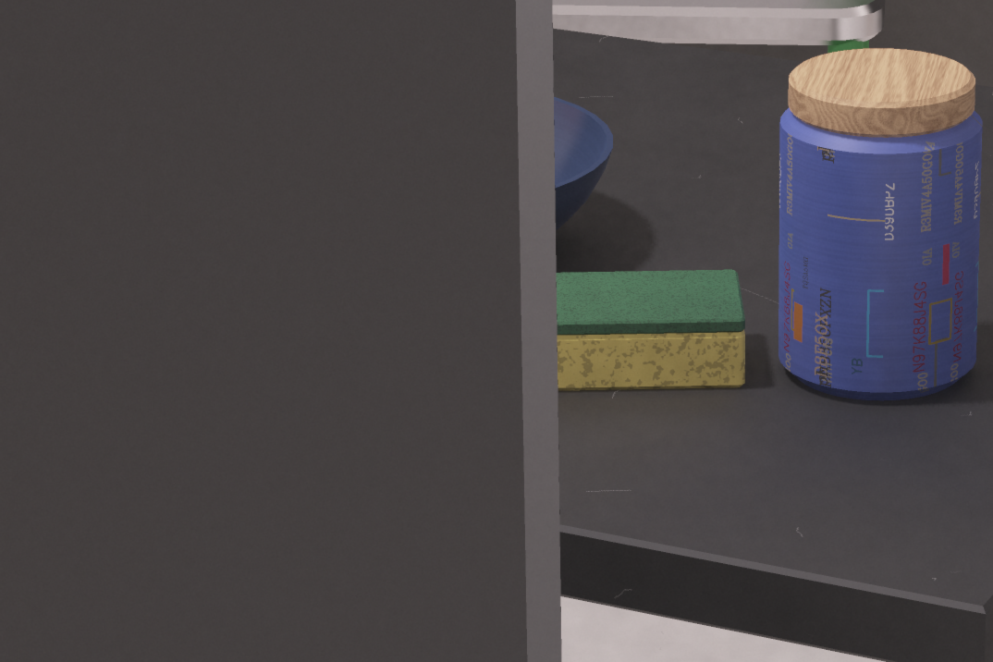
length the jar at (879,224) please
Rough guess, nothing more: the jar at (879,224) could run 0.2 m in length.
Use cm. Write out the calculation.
Depth ~ 157.4 cm
Endpoints: (874, 400), (883, 48)
Size in pixels = sqrt((883 - 874)**2 + (400 - 48)**2) = 352 px
Focal length ~ 3860 px
Physical size = depth * size in pixels / focal length = 157.4 * 352 / 3860 = 14.4 cm
